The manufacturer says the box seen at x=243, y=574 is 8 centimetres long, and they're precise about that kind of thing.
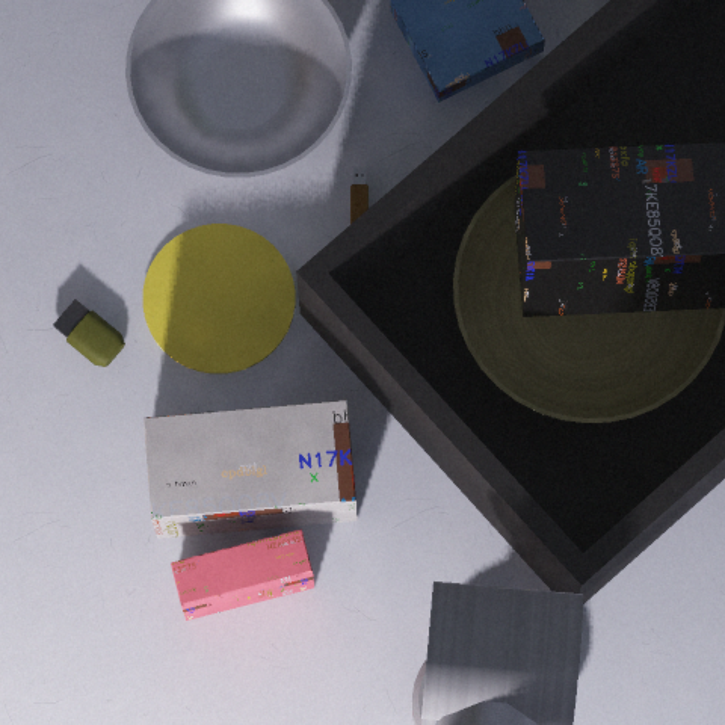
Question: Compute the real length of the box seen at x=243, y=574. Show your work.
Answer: True size: about 8.0 cm (given)
So the length is 8.0 cm.
